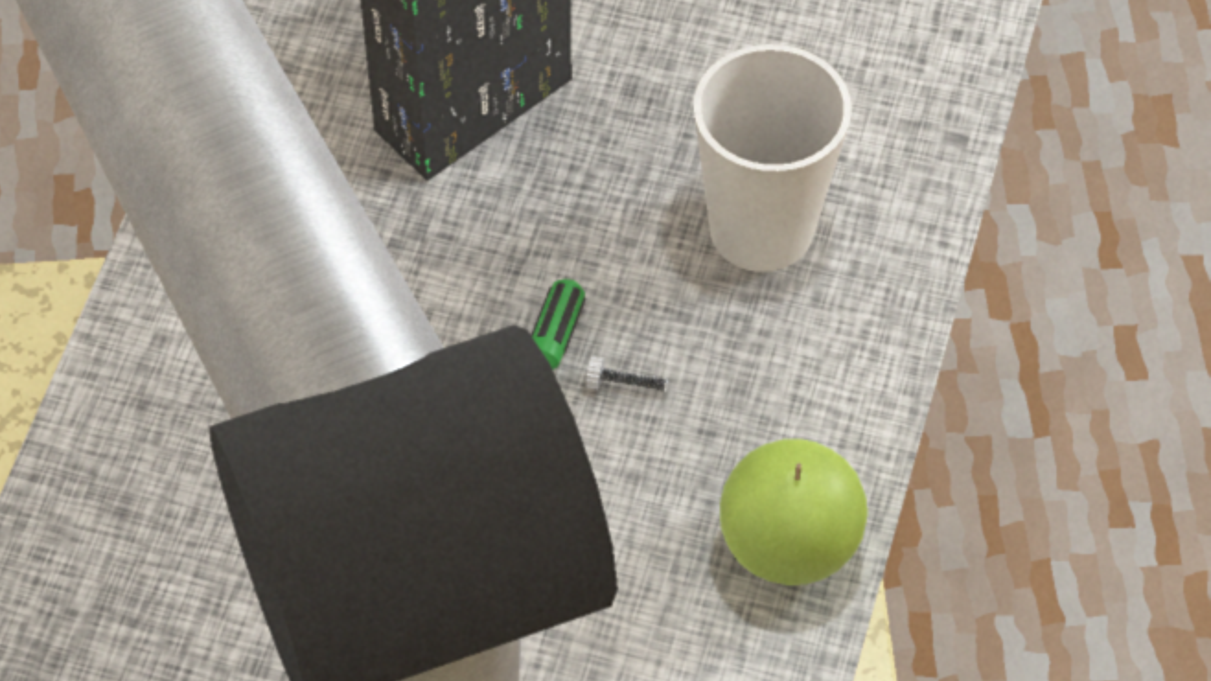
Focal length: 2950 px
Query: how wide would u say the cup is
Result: 0.06 m
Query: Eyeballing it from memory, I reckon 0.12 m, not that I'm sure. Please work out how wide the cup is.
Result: 0.06 m
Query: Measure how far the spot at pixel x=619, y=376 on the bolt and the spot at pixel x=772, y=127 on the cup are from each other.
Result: 0.13 m
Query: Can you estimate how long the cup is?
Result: 0.1 m
